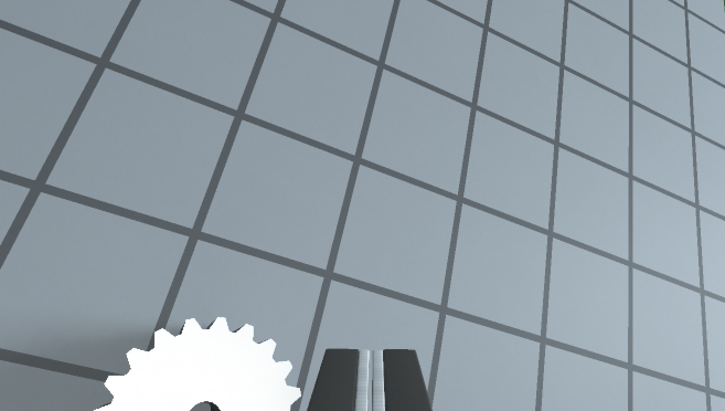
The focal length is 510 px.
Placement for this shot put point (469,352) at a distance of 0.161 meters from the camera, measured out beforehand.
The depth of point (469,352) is 0.161 meters.
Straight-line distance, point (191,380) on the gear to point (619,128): 0.196 meters.
